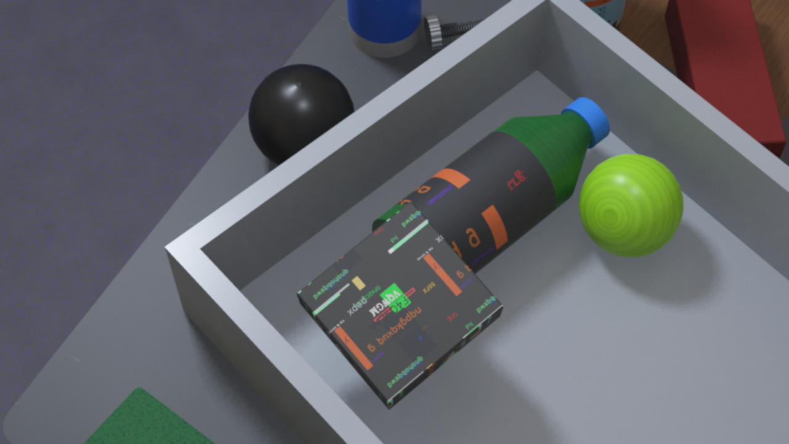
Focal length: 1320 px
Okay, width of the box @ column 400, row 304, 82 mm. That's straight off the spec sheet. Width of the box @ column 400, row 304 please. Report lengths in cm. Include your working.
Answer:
Real size ≈ 8.2 cm (your figure)
Answer: 8.2 cm
